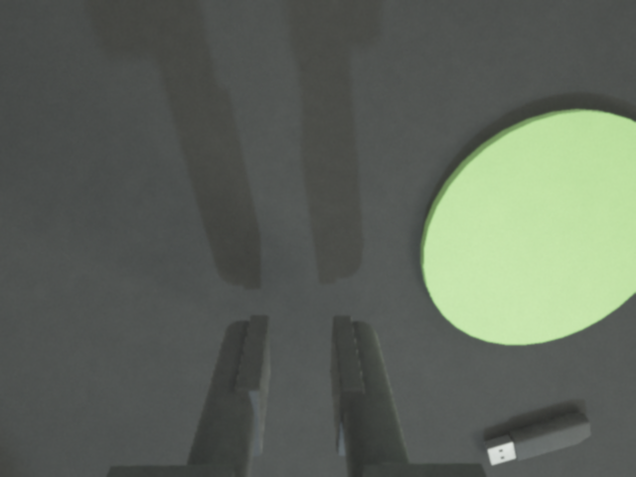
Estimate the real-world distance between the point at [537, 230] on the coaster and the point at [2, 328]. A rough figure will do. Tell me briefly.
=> About 20 centimetres apart.
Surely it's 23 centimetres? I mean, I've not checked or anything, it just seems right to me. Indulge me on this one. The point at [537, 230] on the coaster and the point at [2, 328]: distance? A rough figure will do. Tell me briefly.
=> approx 20 centimetres
